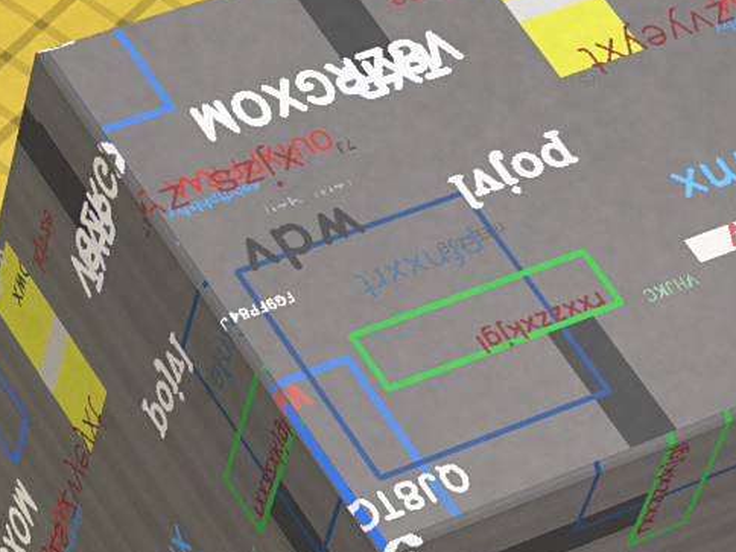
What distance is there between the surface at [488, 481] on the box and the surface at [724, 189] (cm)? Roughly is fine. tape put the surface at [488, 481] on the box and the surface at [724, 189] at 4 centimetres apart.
4
